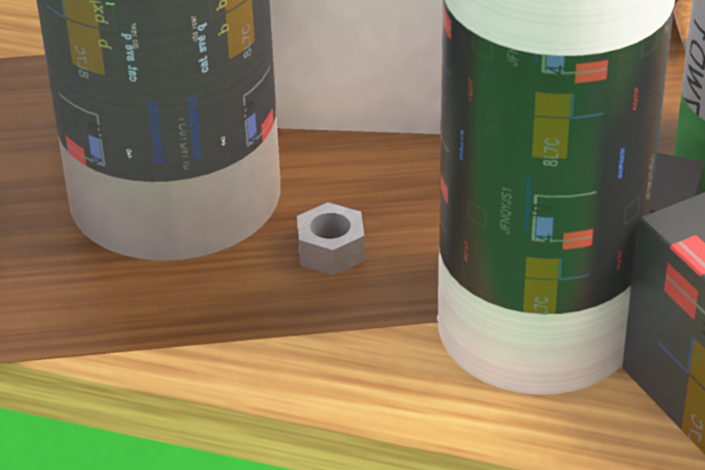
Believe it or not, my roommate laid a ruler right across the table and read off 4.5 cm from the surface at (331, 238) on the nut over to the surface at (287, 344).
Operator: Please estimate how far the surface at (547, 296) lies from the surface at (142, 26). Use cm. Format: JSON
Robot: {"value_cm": 12.5}
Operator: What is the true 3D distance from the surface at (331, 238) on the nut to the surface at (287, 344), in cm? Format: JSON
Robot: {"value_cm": 4.5}
